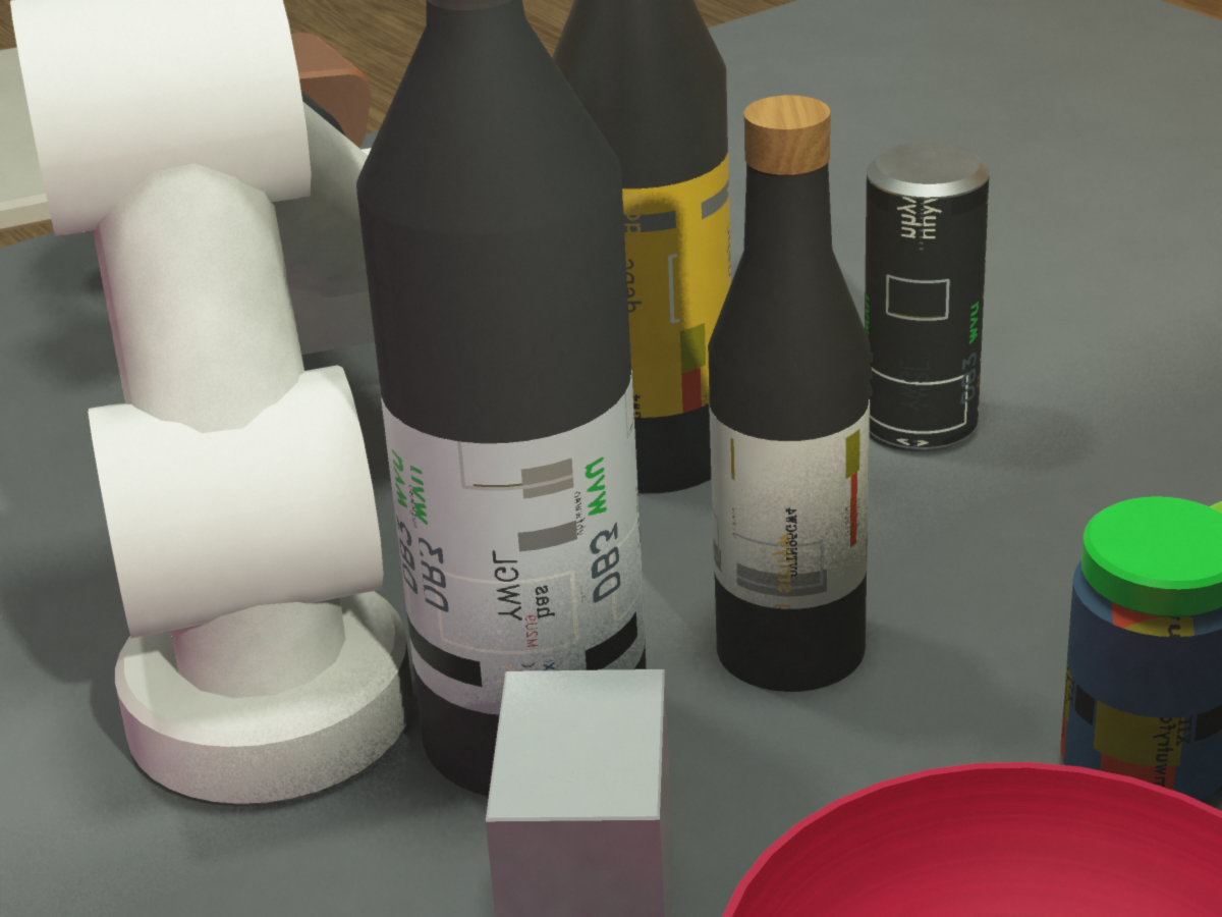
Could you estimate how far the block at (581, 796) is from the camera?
About 68.4 centimeters.
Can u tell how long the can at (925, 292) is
About 14 centimeters.
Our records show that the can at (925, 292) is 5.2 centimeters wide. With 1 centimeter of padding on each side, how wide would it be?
7.2 centimeters.
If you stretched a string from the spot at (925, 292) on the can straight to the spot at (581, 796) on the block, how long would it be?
About 36 centimeters.
